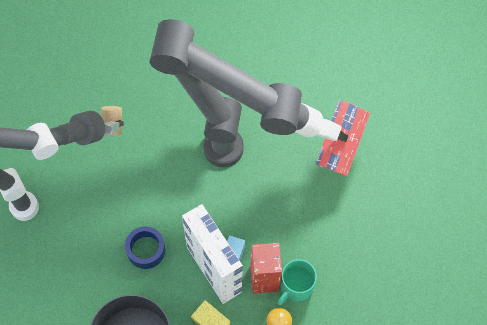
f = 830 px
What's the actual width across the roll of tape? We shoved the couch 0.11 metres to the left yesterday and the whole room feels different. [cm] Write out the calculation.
Depth ~ 217.1 cm
Edge pixels: (127, 253), (163, 241)
Apparent span = sqrt((163 - 127)**2 + (253 - 241)**2) = 38 px
Physical span = depth * apparent span / focal length = 217.1 * 38 / 830 = 9.9 cm
